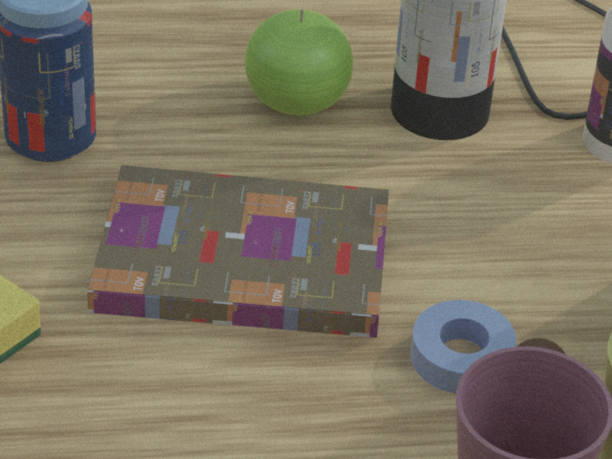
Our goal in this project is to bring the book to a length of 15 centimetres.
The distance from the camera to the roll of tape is 112 centimetres.
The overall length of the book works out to 18.6 centimetres.
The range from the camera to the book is 114.2 centimetres.
